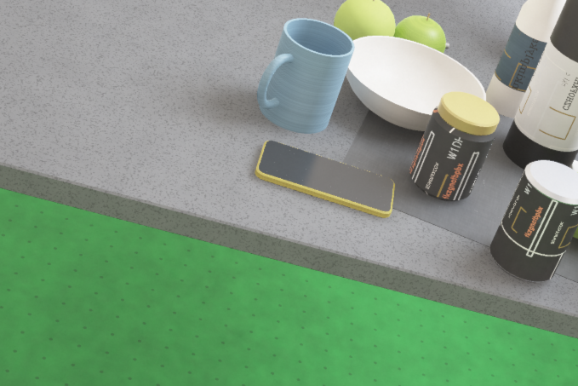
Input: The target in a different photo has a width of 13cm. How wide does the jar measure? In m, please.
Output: 0.07
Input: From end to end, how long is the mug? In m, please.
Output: 0.13
